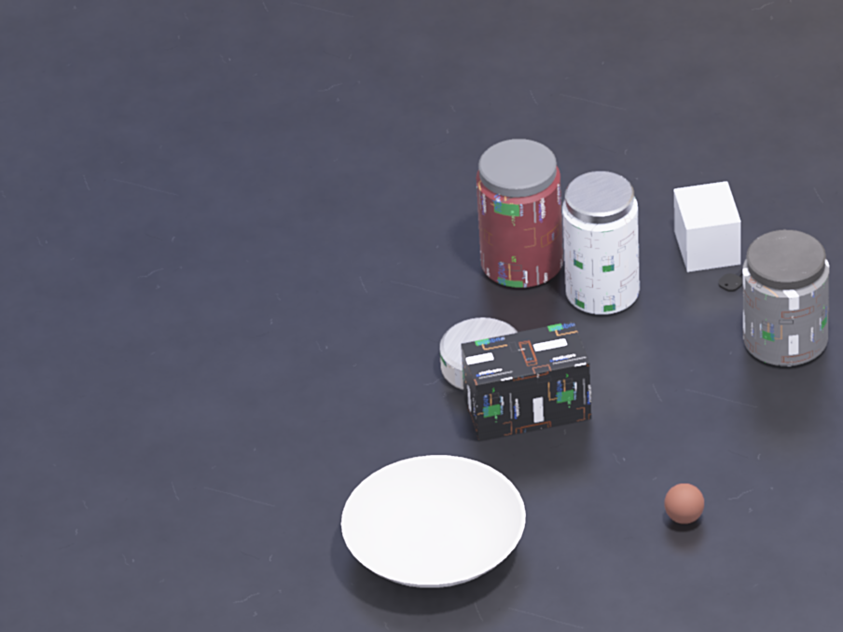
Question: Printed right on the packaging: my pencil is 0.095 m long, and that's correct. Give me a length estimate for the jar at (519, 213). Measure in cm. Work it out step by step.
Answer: Distance from the camera ≈ 455.8 cm
Edge pixels: (516, 139), (523, 286)
Span in the image = √((523 − 516)² + (286 − 139)²) = 147 px
Focal length ≈ 4320 px
Real span = distance from the camera × span in the image ÷ focal length = 455.8 × 147 ÷ 4320 = 15.5 cm
